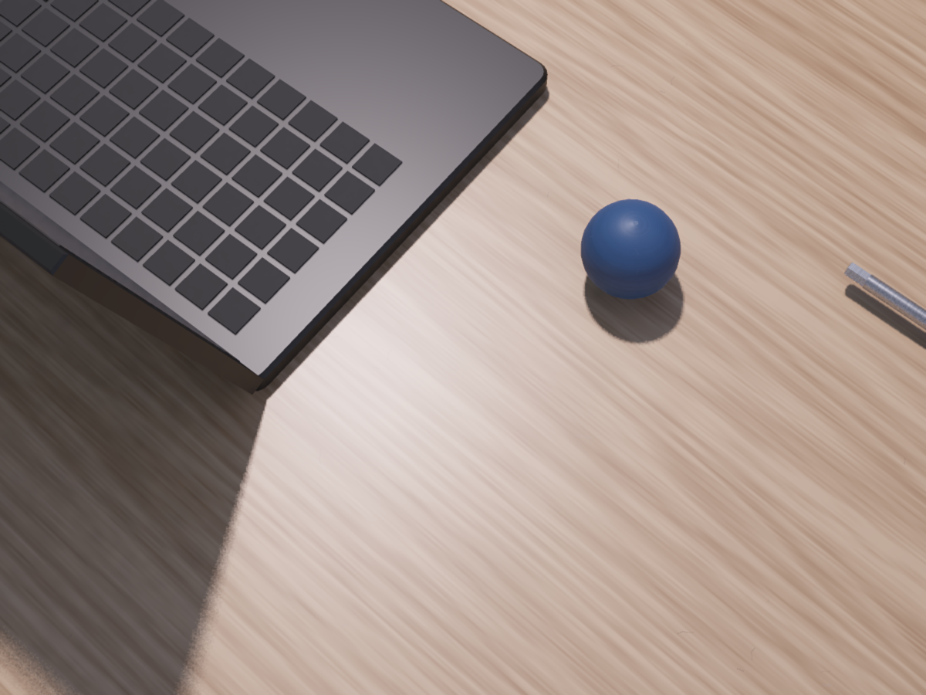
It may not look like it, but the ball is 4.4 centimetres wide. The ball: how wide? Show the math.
Real size = 4.4 cm (given)
There's nothing to calculate: the width is 4.4 cm.
